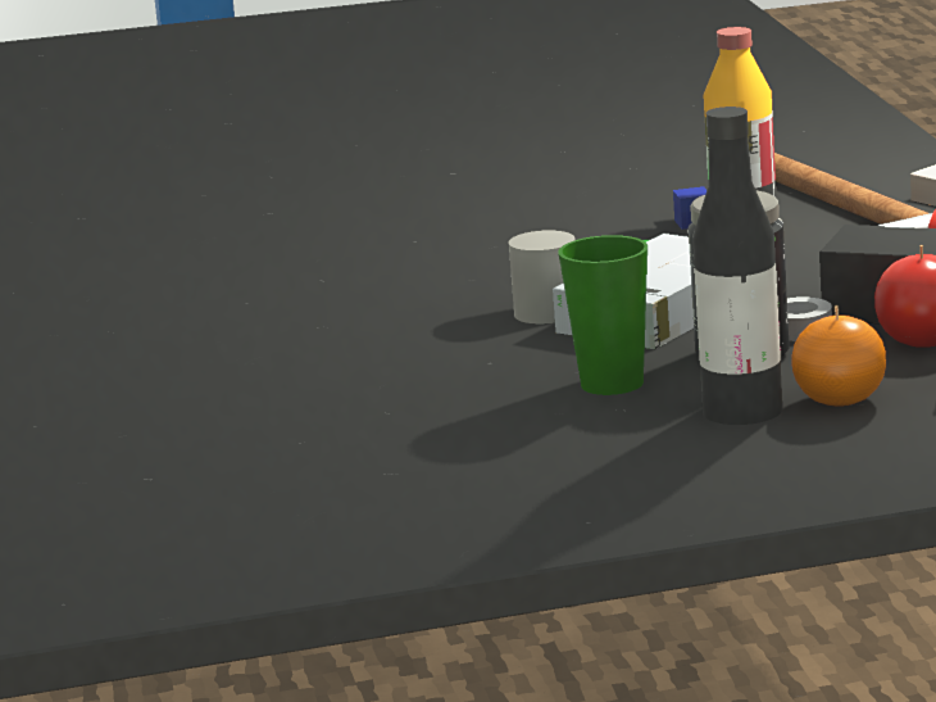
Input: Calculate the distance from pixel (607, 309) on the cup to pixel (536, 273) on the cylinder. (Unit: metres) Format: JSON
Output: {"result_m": 0.2}
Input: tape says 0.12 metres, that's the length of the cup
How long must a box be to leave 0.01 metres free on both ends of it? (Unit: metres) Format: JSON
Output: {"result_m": 0.14}
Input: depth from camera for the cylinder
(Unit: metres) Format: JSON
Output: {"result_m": 2.41}
